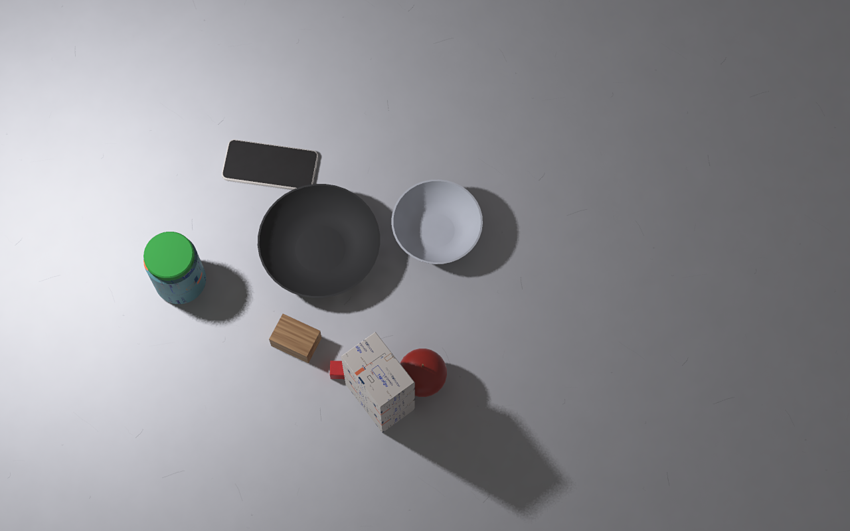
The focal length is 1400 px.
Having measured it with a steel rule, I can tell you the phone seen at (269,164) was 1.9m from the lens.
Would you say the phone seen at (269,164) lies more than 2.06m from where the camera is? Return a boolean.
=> false
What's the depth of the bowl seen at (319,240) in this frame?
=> 1.87m
